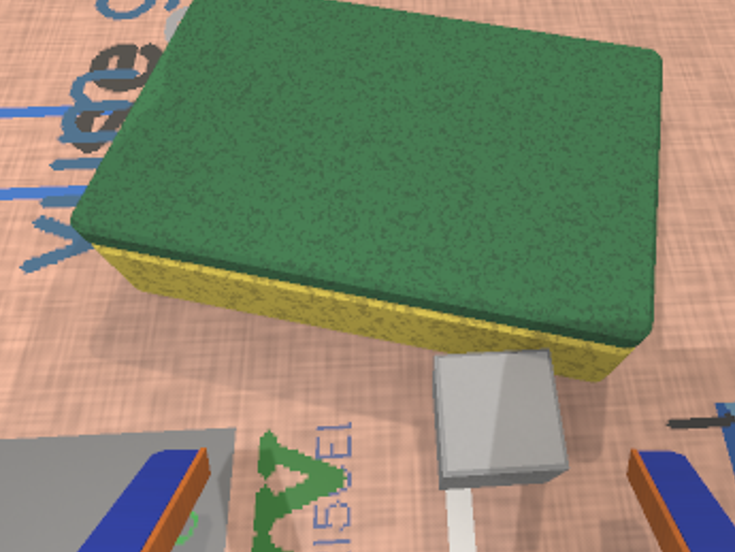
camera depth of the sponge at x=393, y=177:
100 millimeters.
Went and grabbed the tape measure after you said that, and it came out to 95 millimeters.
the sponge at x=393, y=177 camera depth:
95 millimeters.
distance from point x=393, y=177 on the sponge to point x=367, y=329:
28 millimeters.
